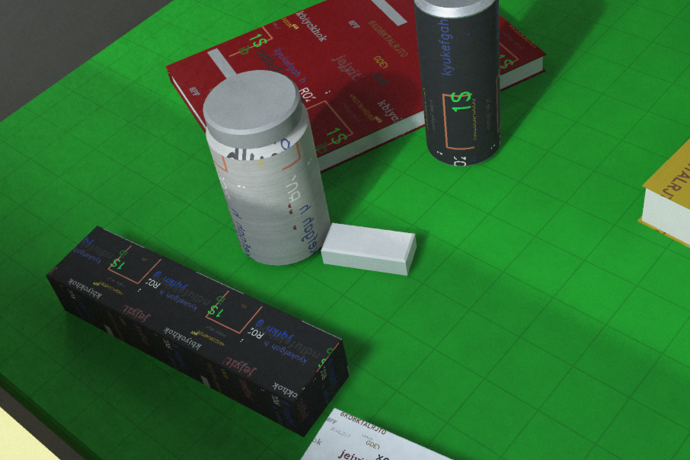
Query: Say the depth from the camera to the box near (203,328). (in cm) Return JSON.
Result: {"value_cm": 57.2}
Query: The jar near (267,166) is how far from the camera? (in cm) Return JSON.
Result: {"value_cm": 57.6}
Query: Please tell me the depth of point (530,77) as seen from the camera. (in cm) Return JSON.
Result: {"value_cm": 74.5}
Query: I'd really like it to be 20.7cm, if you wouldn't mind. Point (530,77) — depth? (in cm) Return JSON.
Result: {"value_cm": 74.5}
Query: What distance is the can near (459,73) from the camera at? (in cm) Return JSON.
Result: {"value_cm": 62.3}
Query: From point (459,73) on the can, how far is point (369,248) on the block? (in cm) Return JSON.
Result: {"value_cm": 12.6}
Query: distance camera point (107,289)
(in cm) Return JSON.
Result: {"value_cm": 60.3}
